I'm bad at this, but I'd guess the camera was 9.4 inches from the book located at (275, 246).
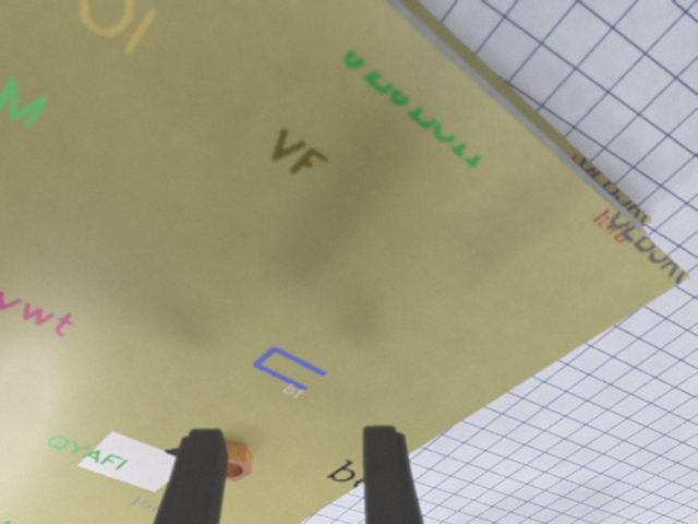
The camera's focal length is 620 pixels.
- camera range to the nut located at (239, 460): 5.9 inches.
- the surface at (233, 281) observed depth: 4.7 inches.
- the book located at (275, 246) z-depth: 4.5 inches.
